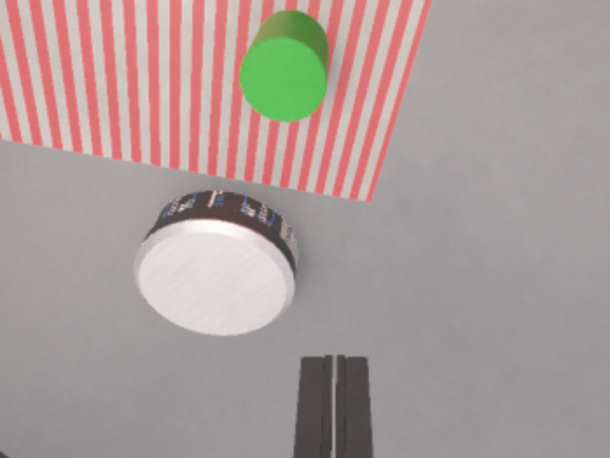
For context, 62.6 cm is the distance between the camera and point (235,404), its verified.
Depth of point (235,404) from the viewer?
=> 62.6 cm.
